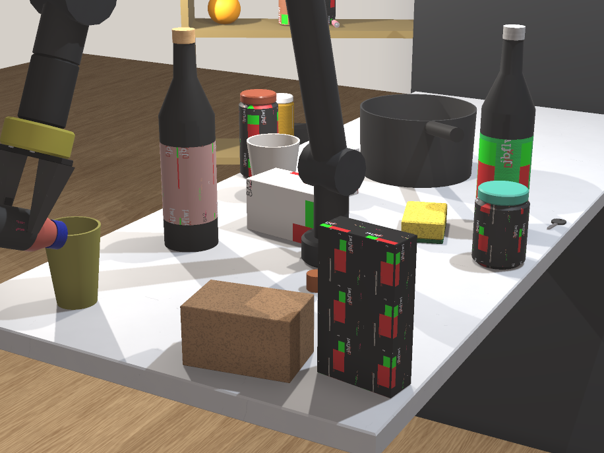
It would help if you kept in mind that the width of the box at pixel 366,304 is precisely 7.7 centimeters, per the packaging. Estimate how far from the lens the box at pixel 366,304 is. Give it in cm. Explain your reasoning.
Physical span = 7.7 cm, as given
Opposite edges: (318, 304), (413, 309)
Apparent span = sqrt((413 - 318)**2 + (309 - 304)**2) = 95 px
Focal length ~ 1030 px
Distance = focal length * physical span / apparent span = 1030 * 7.7 / 95 = 83.5 cm
